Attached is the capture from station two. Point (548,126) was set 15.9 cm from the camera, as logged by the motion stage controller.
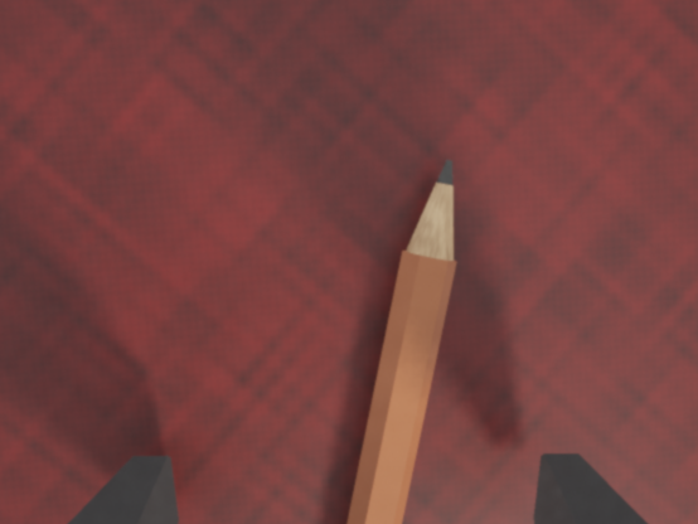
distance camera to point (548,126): 15.9 cm
